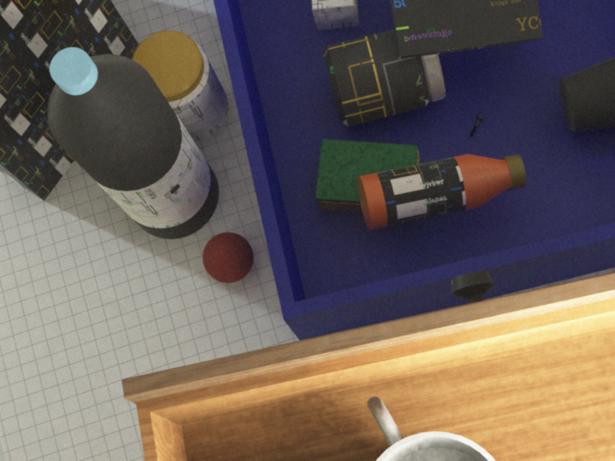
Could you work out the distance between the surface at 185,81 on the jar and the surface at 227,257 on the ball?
~16.1 centimeters
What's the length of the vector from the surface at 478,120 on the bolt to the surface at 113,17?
~34.9 centimeters
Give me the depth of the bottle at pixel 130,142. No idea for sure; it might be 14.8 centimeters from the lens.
~91 centimeters
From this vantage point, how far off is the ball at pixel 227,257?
~107.9 centimeters
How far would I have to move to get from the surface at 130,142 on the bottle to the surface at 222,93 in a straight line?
~23.9 centimeters
